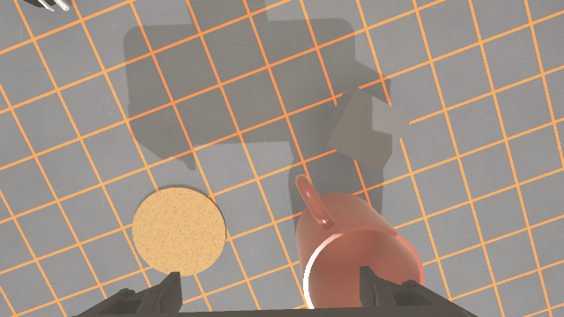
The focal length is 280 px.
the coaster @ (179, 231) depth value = 26.3cm
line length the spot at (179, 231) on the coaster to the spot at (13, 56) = 20.7cm
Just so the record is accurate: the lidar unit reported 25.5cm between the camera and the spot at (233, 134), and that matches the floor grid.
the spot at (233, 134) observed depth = 25.5cm
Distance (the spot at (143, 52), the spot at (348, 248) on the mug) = 25.5cm
